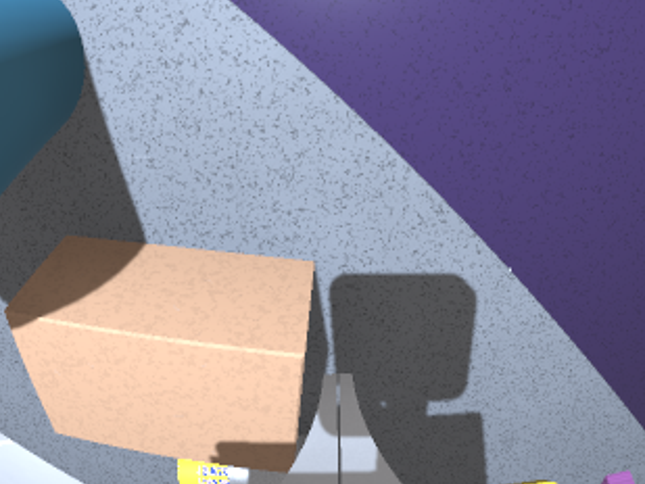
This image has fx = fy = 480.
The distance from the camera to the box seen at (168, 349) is 12.7 cm.
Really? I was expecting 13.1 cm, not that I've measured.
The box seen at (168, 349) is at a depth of 12.7 cm.
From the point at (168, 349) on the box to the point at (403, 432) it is 13.6 cm.
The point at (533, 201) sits 97.7 cm from the camera.
